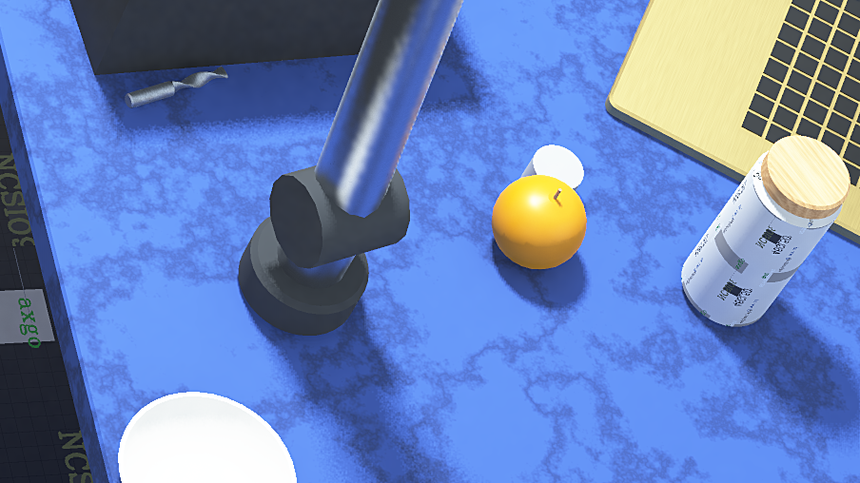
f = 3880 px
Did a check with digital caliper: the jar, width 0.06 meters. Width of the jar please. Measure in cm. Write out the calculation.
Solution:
True size: about 6.0 cm, as given
Answer: 6.0 cm
